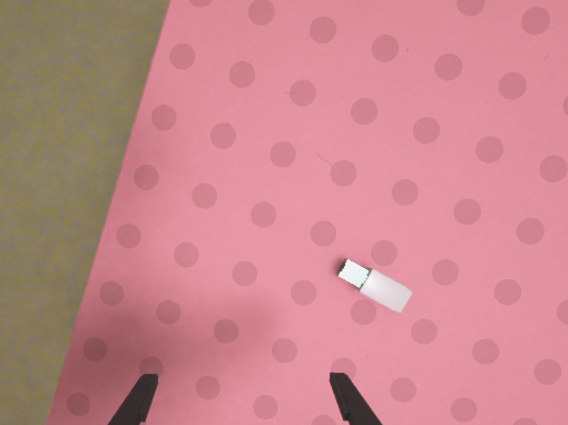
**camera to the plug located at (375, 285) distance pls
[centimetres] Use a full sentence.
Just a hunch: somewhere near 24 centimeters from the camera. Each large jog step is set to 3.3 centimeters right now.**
The plug located at (375, 285) is at a depth of 20.7 centimeters.

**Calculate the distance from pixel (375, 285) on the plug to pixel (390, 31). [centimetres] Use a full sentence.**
The vector from pixel (375, 285) on the plug to pixel (390, 31) has a length of 15.3 centimeters.

